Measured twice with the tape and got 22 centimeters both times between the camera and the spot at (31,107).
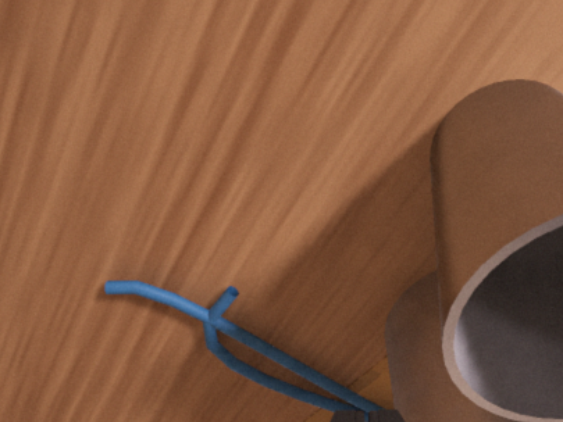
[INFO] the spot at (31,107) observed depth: 22 centimeters
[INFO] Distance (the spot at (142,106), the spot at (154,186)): 3 centimeters
